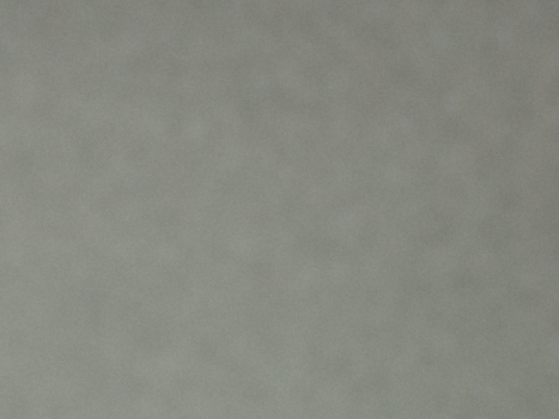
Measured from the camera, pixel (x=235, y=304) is 18.8 inches away.
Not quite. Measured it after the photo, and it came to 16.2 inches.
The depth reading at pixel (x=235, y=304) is 16.2 inches.
